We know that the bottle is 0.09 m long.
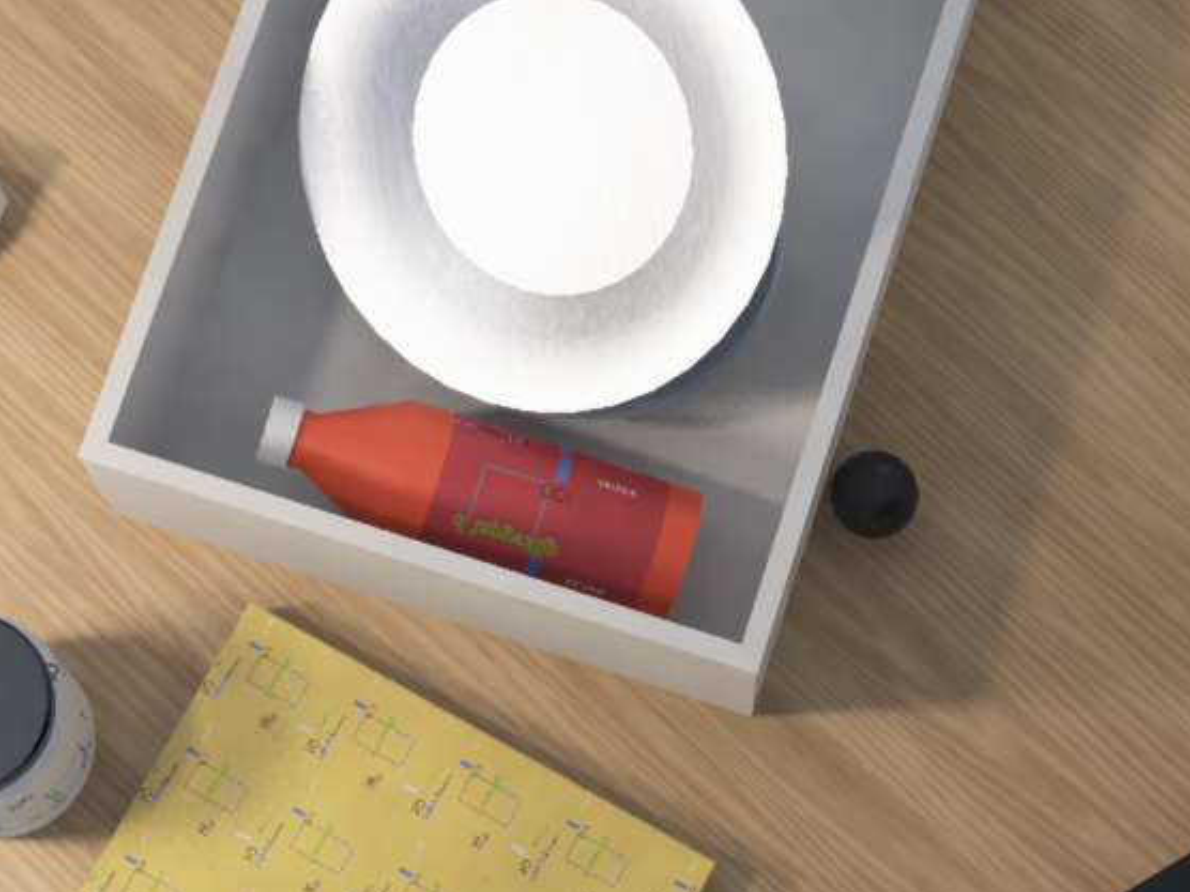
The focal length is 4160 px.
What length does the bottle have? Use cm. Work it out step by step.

True size ~ 9.0 cm (given)
So the length is 9.0 cm.
